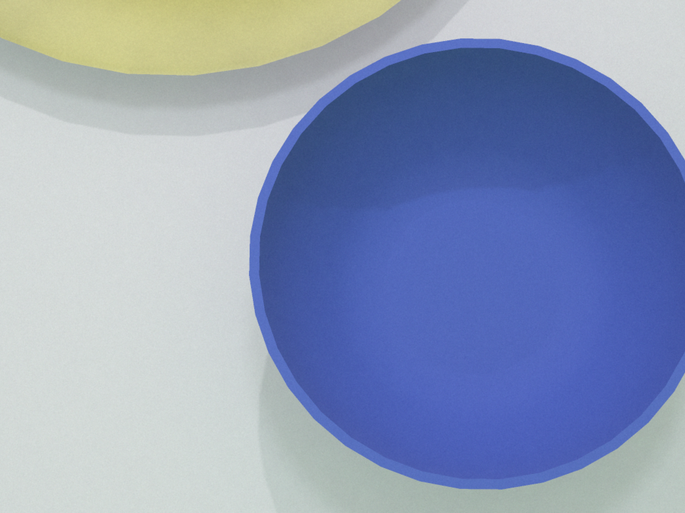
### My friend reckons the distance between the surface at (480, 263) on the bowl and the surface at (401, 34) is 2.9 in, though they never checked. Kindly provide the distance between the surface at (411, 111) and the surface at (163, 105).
Around 3.3 in.

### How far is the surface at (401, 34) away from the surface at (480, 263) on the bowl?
Around 3.2 in.

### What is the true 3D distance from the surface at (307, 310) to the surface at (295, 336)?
Around 0.5 in.

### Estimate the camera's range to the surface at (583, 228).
Around 25.7 in.

